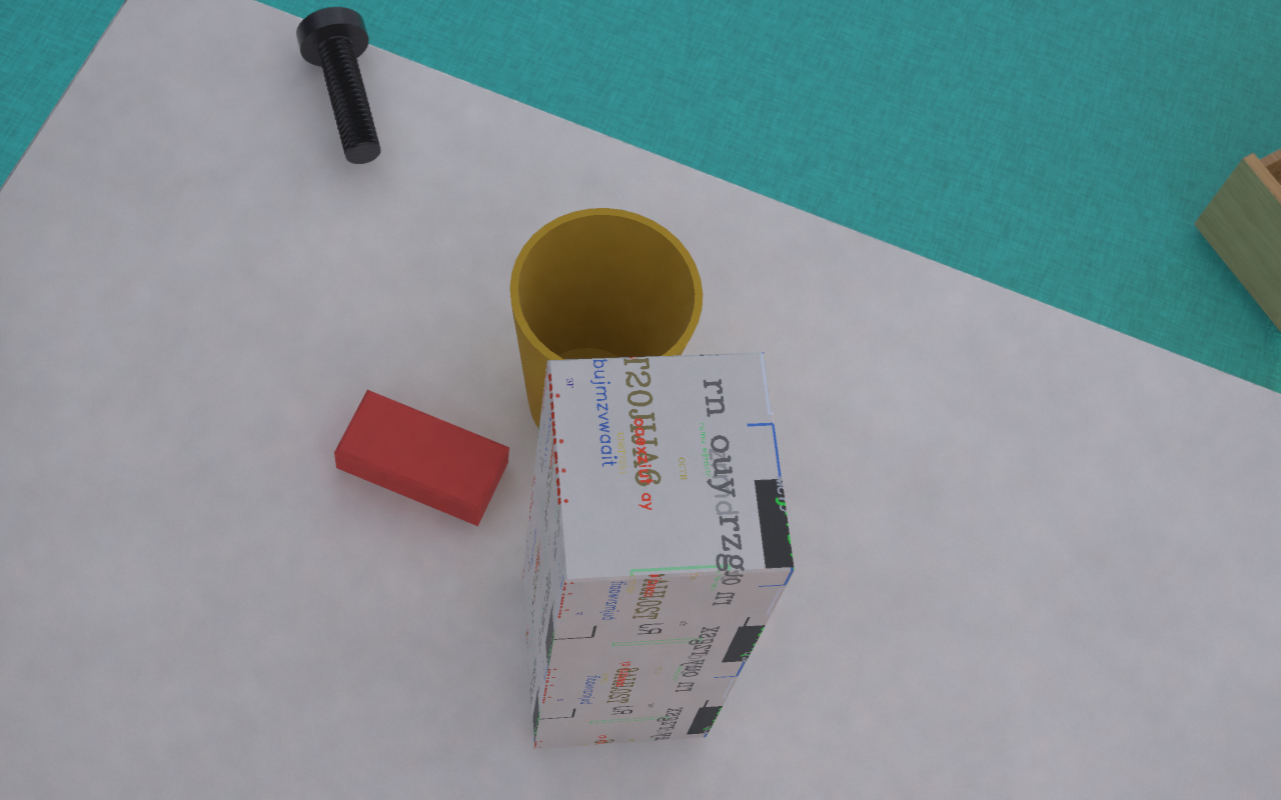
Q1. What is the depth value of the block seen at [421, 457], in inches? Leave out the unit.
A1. 27.2

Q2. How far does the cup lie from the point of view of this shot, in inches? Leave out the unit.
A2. 27.6

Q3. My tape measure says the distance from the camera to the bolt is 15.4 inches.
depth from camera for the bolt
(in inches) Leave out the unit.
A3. 15.4

